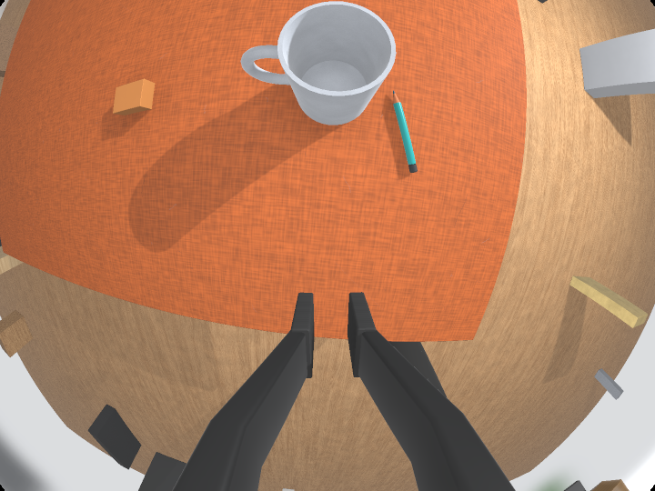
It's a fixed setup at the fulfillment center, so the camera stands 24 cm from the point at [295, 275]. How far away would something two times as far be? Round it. 48 cm
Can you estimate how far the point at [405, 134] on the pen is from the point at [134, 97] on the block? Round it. 26 cm
